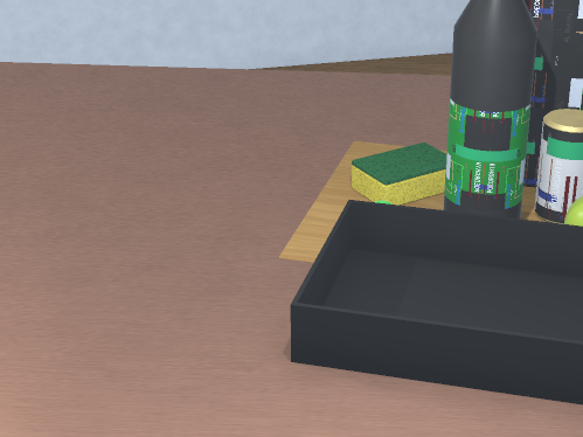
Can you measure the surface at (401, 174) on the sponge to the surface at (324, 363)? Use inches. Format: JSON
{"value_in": 13.7}
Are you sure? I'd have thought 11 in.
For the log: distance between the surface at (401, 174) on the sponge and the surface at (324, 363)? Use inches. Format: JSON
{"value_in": 13.7}
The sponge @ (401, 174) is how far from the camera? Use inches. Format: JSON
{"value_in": 46.7}
